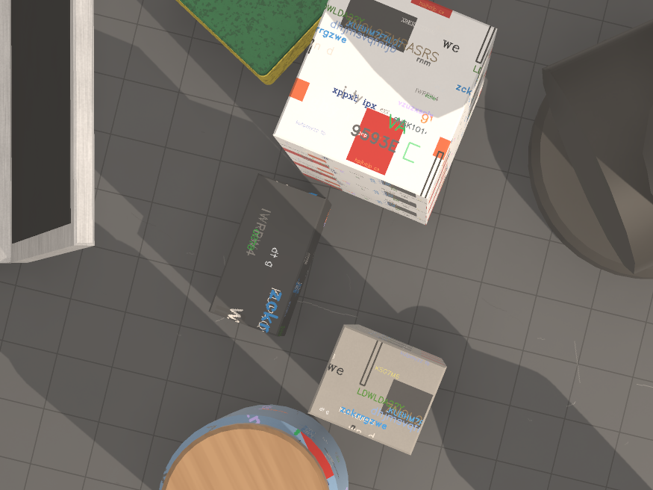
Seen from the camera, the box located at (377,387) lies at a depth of 74.7 centimetres.
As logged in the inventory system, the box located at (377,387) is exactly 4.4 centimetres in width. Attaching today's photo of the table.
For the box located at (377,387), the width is 4.4 centimetres.
